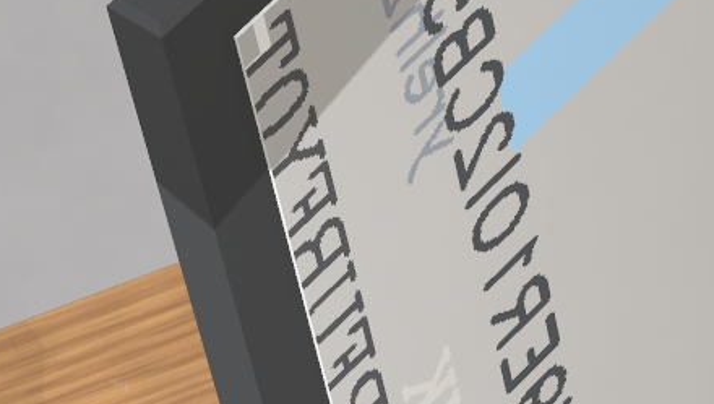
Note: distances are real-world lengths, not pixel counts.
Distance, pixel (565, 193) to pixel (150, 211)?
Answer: 154.3 cm
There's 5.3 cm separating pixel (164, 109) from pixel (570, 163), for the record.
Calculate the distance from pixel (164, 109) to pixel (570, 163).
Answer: 5.3 cm
